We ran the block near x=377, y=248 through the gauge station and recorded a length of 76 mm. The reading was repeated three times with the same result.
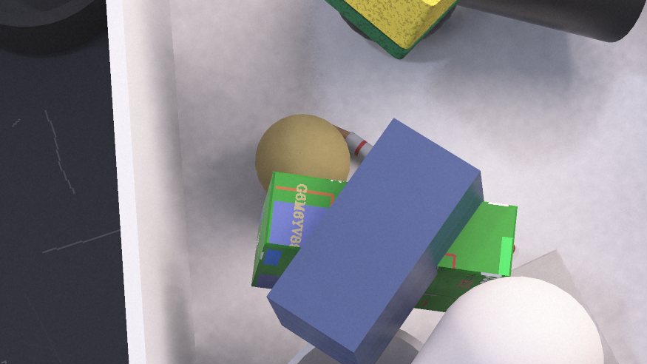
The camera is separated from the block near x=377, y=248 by 592 mm.
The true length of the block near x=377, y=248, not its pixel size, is 76 mm.
